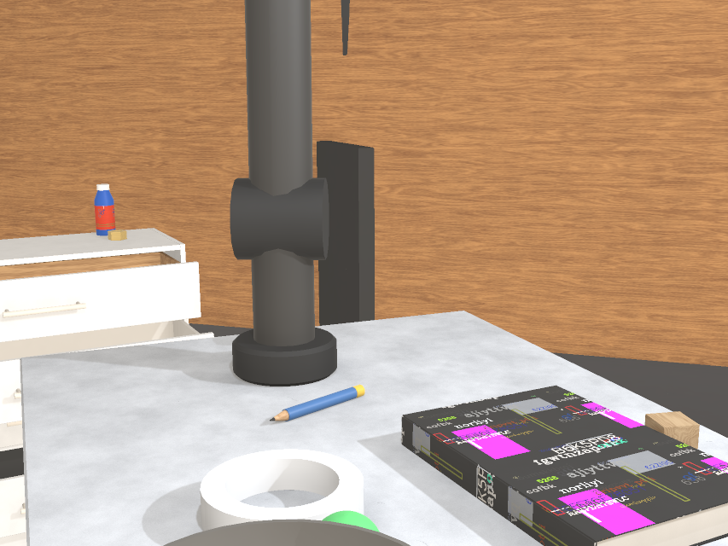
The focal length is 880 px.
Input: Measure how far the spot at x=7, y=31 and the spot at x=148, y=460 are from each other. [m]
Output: Around 3.905 metres.
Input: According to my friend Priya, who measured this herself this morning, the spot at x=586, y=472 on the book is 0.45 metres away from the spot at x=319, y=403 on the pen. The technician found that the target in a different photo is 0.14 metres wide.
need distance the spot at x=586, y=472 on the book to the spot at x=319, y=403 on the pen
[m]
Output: 0.45 metres.
